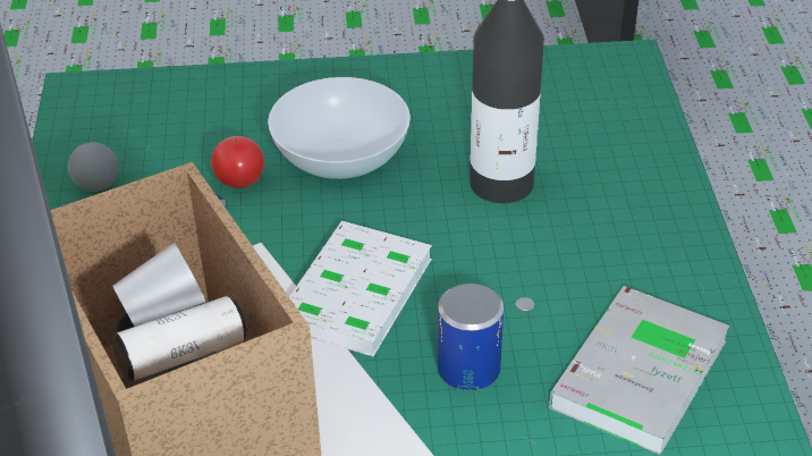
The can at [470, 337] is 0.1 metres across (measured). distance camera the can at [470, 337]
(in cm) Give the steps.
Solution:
Physical size ≈ 10.0 cm (given)
Edges: (438, 337), (501, 337)
Size in pixels = 501 - 438 = 63 px
Focal length ≈ 1320 px
Distance from the camera = focal length × physical size / size in pixels = 1320 × 10.0 / 63 = 209.5 cm
